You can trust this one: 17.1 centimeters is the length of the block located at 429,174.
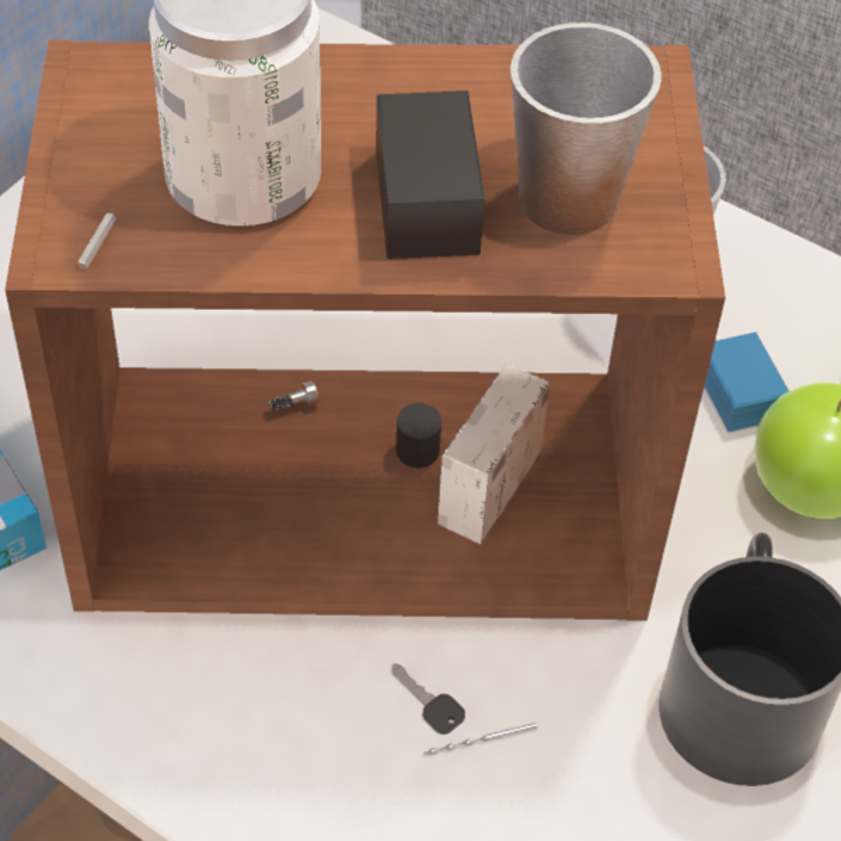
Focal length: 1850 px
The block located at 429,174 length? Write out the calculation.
True size = 17.1 cm (as stated)
There's nothing to calculate: the length is 17.1 cm.
